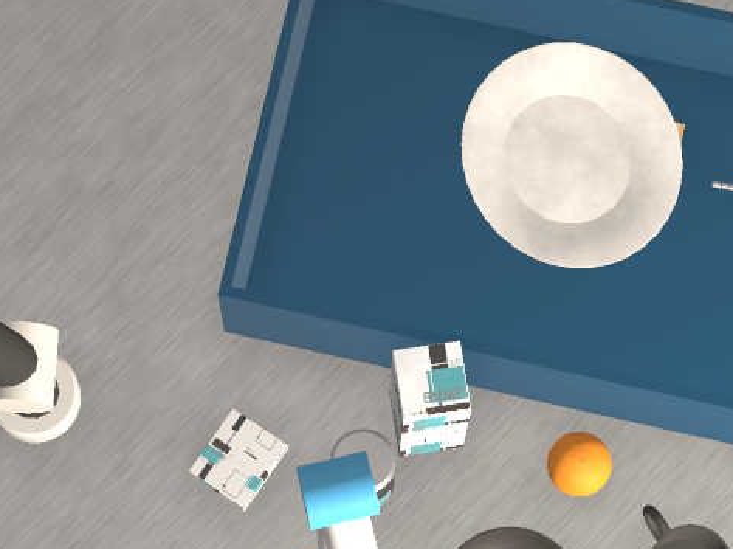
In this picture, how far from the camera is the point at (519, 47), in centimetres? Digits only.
319
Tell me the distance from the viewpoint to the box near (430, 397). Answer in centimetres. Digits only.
289
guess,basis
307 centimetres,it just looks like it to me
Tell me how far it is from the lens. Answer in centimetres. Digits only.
289
